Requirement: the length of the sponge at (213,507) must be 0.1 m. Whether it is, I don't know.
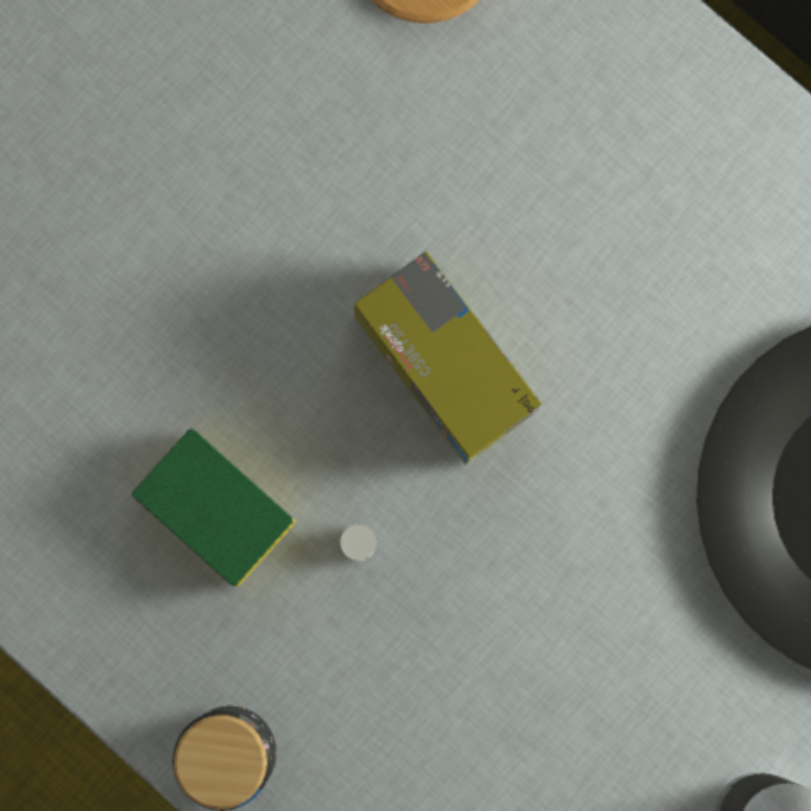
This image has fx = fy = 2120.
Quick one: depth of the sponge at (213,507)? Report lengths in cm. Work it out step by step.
True size ~ 9.9 cm
Edges: (160, 460), (266, 555)
Size in pixels = sqrt((266 - 160)**2 + (555 - 460)**2) = 142 px
Depth = focal length * true size / size in pixels = 2120 * 9.9 / 142 = 147.8 cm
